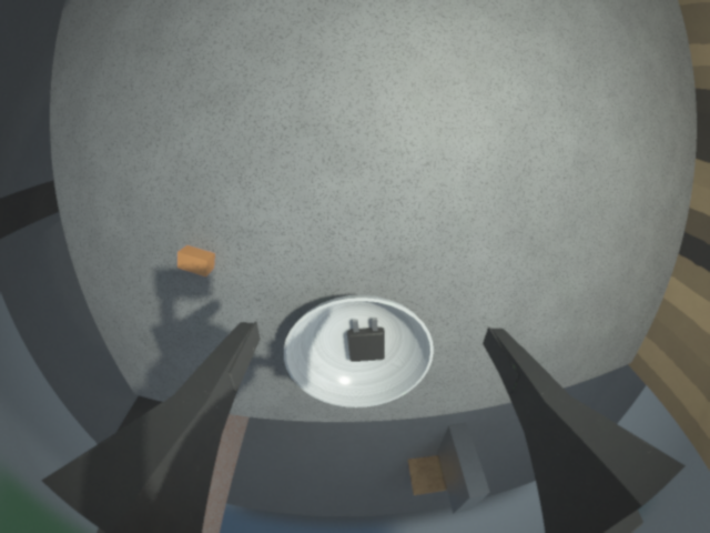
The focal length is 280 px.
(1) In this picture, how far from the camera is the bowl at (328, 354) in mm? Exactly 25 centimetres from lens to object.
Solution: 250 mm
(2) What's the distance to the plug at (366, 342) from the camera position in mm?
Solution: 231 mm
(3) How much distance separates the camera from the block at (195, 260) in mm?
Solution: 194 mm
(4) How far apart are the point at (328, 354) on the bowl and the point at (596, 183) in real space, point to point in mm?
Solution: 312 mm
